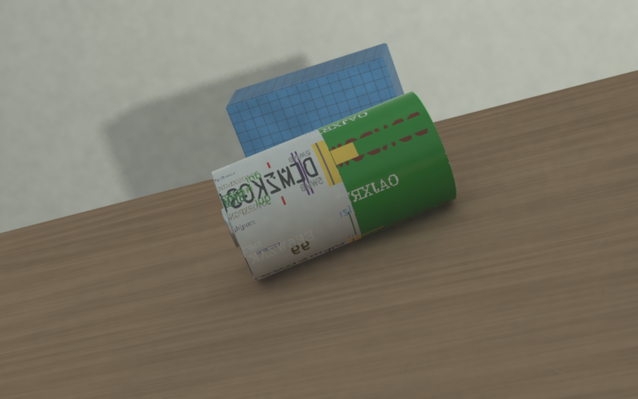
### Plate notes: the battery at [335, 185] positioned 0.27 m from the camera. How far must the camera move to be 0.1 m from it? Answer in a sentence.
That would be 0.17 m.

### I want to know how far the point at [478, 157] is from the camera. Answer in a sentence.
That's 0.307 m.

